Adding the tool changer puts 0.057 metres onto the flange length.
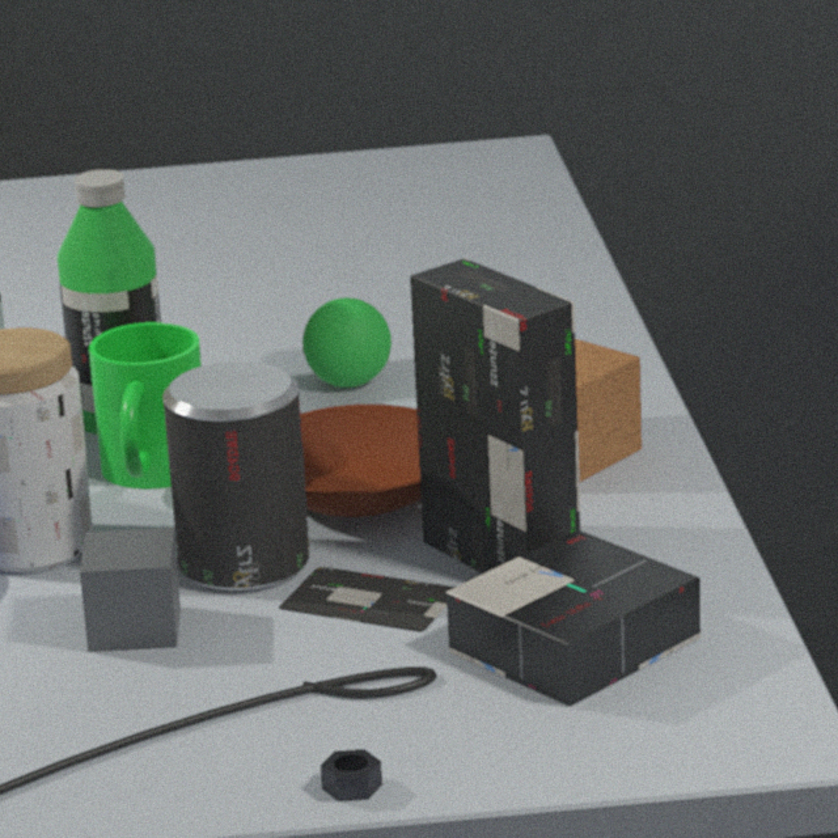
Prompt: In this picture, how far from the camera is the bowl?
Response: It's 1.8 metres away.

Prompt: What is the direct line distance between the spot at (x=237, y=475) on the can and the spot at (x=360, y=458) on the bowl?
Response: Approximately 0.2 metres.

